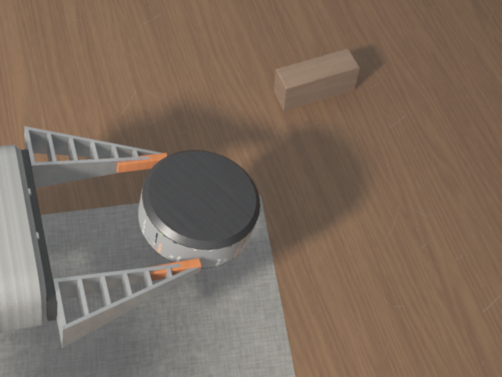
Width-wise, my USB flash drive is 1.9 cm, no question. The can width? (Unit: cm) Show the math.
Depth ≈ 51.0 cm
Edge pixels: (141, 196), (257, 221)
Size in pixels = √((257 - 141)² + (221 - 196)²) = 119 px
Focal length ≈ 730 px
True size = depth × size in pixels / focal length = 51.0 × 119 / 730 = 8.3 cm
